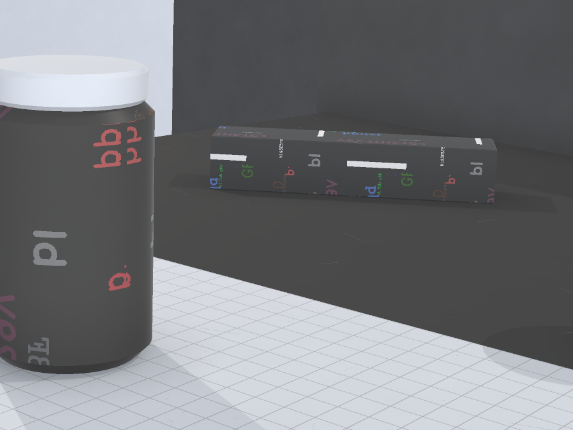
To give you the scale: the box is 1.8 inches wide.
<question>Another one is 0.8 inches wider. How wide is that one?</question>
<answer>2.6 inches</answer>
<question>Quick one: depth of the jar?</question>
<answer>~20.4 inches</answer>
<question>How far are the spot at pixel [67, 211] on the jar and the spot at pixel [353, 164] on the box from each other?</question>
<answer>~15.4 inches</answer>
